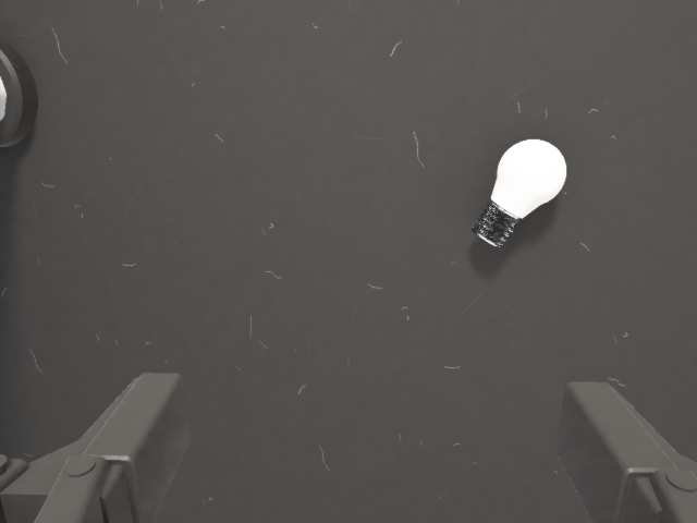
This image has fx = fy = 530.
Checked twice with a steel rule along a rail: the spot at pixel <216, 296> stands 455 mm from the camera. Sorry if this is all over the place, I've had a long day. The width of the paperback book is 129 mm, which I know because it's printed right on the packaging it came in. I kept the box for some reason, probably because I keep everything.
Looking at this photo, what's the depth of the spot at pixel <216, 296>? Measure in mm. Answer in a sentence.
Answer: The distance from the camera to the spot at pixel <216, 296> is 455 mm.
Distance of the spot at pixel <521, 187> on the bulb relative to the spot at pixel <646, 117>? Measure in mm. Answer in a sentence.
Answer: The vector from the spot at pixel <521, 187> on the bulb to the spot at pixel <646, 117> has a length of 104 mm.
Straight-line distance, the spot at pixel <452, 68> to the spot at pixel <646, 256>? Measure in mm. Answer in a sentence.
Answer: Measured in 3D, the distance from the spot at pixel <452, 68> to the spot at pixel <646, 256> is 198 mm.
